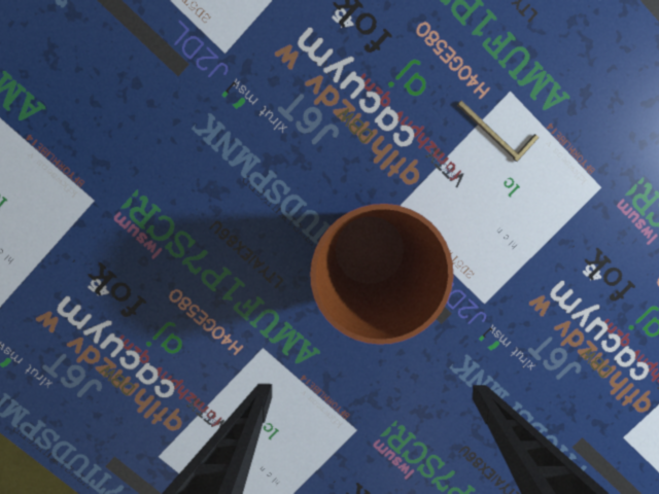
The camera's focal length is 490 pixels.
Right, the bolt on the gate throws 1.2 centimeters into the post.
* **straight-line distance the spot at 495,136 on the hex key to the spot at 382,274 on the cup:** 13 centimeters
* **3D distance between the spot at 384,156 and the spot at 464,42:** 9.8 centimeters
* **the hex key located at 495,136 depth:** 35.2 centimeters
